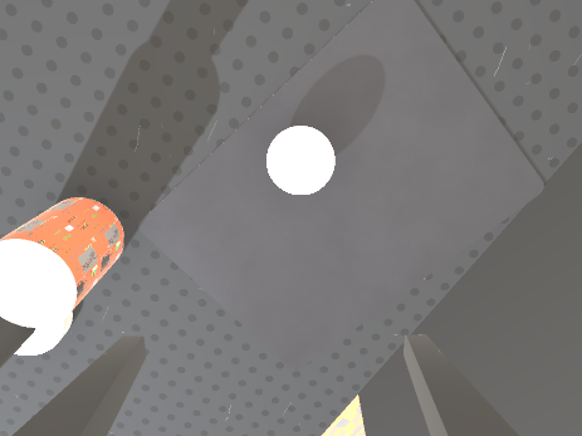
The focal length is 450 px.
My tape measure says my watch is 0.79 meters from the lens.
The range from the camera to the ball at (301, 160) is 0.352 meters.
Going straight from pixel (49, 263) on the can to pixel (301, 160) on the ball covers 0.198 meters.
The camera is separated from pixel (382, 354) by 0.48 meters.
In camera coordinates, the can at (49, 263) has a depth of 0.327 meters.
